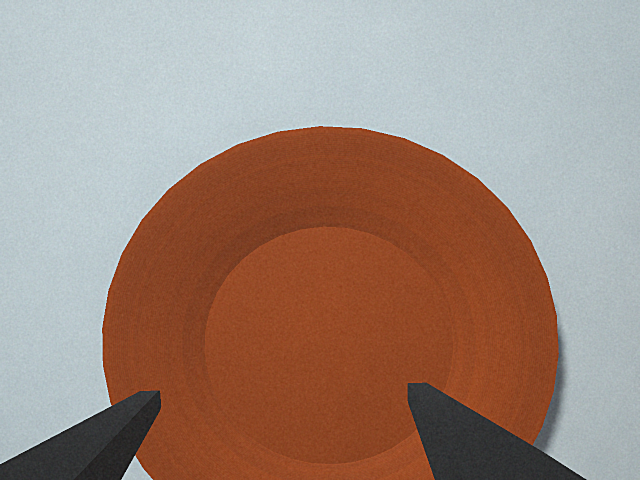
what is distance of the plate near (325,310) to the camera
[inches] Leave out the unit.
9.9
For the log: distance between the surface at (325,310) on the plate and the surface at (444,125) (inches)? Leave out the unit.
4.7
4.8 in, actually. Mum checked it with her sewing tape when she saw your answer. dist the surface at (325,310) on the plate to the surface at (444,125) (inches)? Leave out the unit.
4.8
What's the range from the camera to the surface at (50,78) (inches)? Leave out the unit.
9.7
